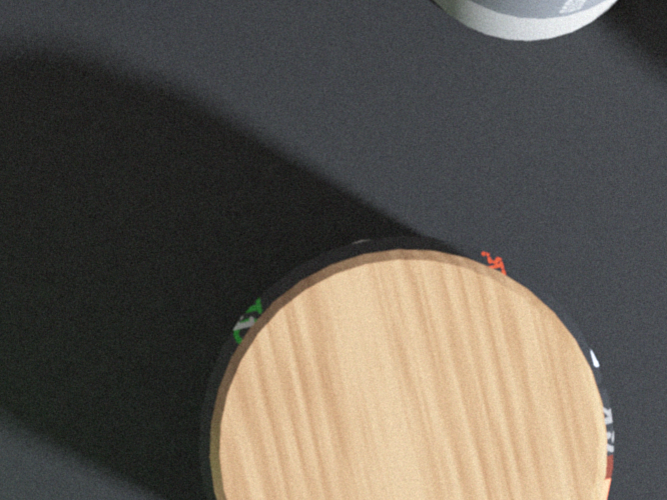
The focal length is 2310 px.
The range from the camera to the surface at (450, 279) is 17.5 in.
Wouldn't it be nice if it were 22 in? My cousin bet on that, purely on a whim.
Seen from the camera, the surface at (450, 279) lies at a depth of 17.5 in.
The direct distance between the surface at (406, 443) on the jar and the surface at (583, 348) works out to 1.7 in.
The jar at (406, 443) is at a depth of 17.5 in.
